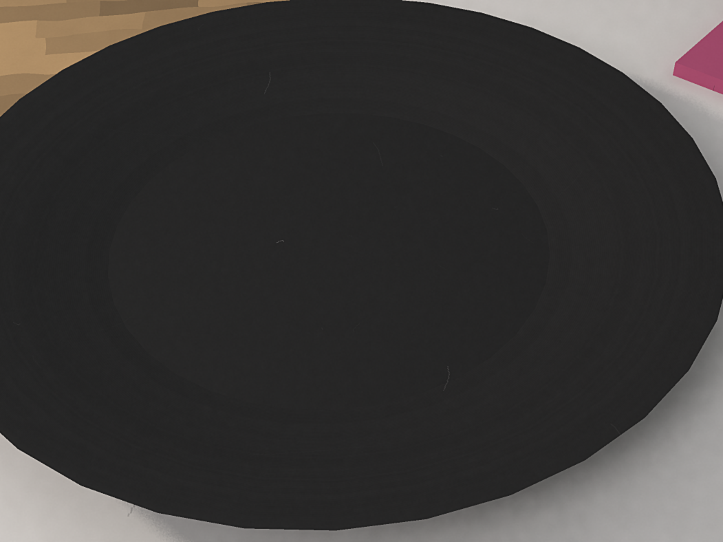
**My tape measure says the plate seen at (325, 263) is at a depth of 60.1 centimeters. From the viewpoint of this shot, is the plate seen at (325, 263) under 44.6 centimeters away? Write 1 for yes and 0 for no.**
0

